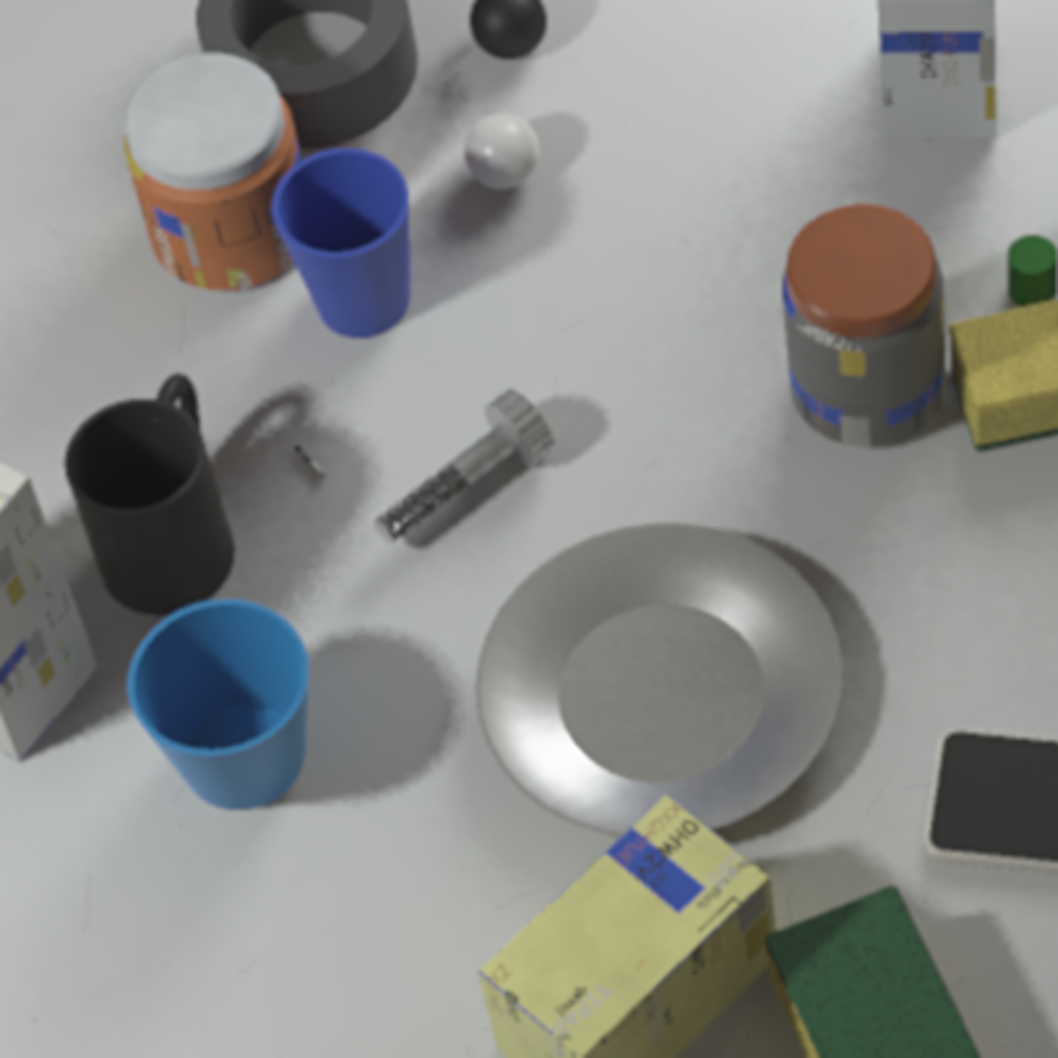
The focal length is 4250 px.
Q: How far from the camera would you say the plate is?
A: 2.09 m
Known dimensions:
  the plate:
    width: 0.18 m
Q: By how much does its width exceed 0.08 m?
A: 0.1 m
